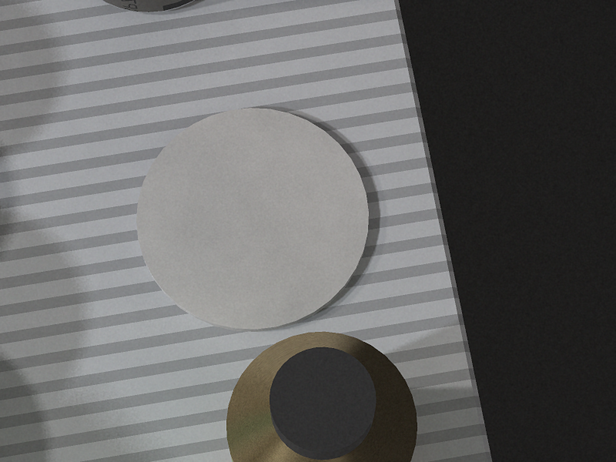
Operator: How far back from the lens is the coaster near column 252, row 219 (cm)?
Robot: 59.9 centimetres
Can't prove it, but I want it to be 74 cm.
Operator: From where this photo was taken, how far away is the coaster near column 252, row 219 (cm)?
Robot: 59.9 centimetres
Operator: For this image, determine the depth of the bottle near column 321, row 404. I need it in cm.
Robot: 45.4 centimetres
